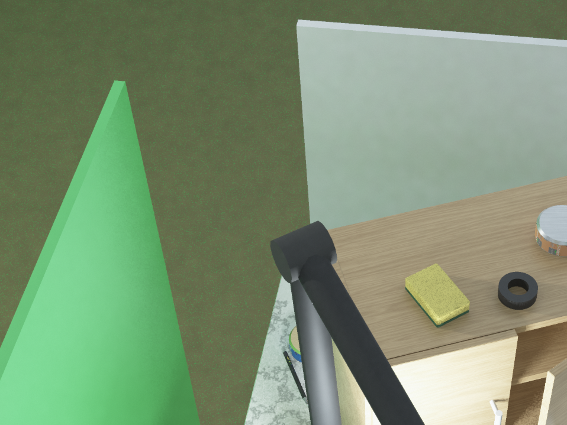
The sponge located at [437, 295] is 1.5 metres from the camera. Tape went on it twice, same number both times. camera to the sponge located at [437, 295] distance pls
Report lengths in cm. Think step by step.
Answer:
Distance = 150.0 cm (given)
Answer: 150.0 cm
